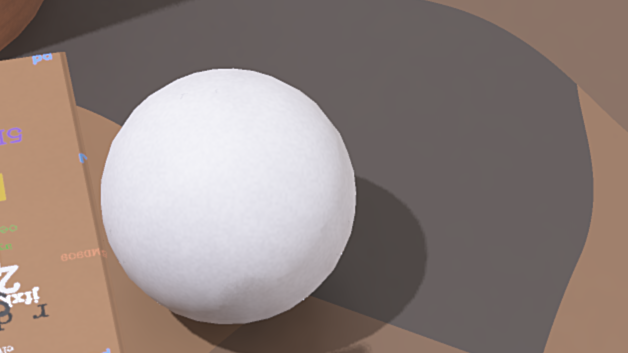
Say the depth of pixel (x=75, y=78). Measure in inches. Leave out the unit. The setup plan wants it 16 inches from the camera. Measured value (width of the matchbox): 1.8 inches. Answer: 14.1
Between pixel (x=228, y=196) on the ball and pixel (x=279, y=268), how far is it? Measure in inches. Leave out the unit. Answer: 0.6
